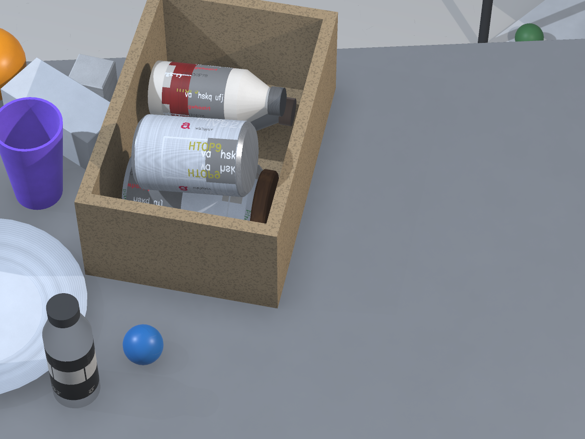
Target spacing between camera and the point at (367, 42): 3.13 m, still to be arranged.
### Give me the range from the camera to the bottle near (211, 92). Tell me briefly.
Measured from the camera, the bottle near (211, 92) is 1.88 m away.

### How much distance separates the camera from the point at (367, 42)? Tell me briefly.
The camera sees the point at (367, 42) at a depth of 3.3 m.

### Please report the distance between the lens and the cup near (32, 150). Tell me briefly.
The range from the camera to the cup near (32, 150) is 1.82 m.

